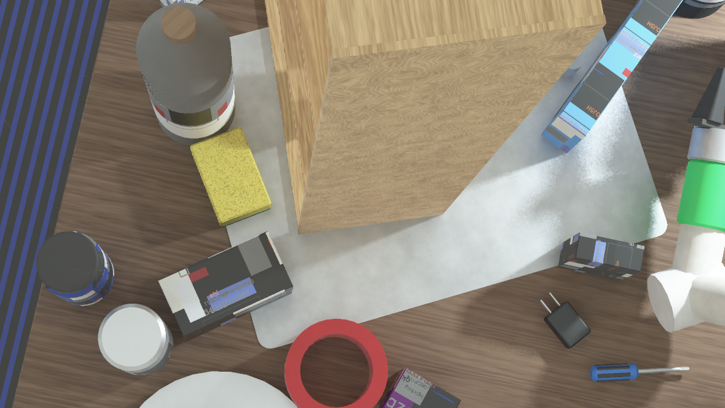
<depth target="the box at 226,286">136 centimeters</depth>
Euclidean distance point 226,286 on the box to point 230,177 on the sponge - 13 centimeters
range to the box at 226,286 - 136 centimeters
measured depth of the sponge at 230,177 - 142 centimeters
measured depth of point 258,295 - 136 centimeters
